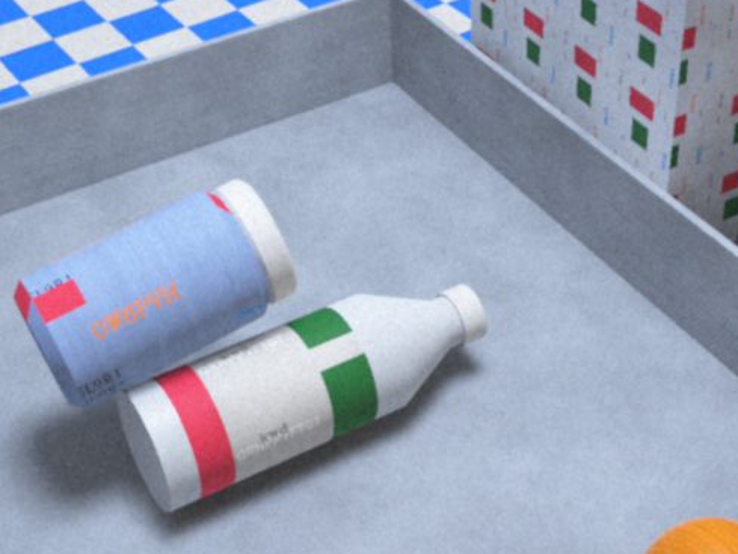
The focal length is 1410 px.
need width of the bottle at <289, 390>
Roughly 5.9 cm.
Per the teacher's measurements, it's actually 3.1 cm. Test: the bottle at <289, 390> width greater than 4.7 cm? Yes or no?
No.
